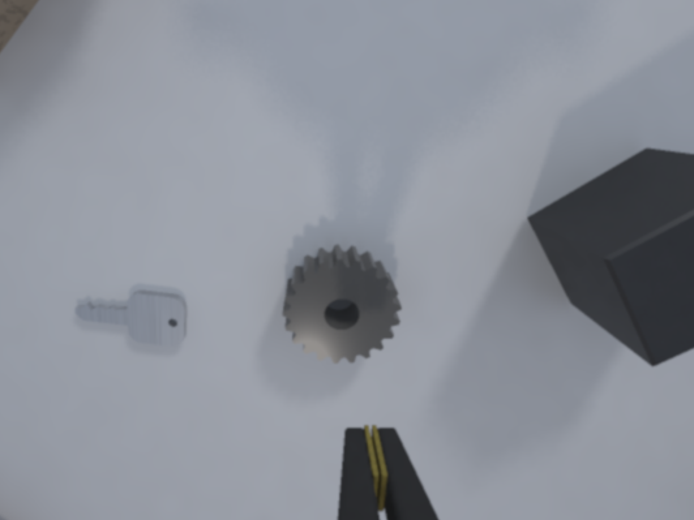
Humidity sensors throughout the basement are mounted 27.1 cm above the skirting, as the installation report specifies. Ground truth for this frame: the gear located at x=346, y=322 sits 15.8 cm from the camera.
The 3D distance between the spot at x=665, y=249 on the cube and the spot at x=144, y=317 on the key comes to 17.8 cm.
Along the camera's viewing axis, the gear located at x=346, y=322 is 15.8 cm out.
